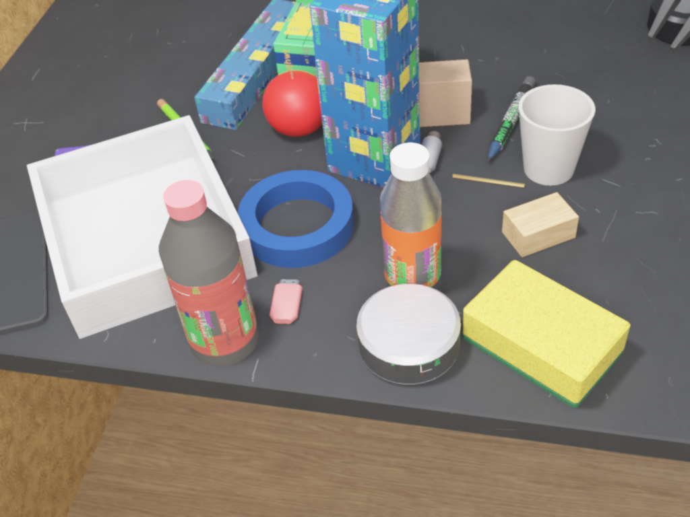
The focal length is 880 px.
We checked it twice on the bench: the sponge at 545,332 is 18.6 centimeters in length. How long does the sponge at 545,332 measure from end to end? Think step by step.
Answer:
True size = 18.6 cm (as stated)
There's nothing to calculate: the length is 18.6 cm.
